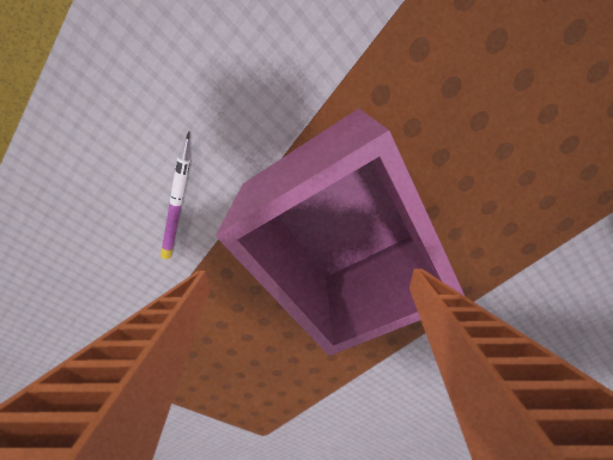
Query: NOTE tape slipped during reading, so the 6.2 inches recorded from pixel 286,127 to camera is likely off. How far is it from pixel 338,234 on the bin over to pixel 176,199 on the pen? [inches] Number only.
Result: 4.6
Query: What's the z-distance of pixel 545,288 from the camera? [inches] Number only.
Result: 9.4
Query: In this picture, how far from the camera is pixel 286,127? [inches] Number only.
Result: 6.7
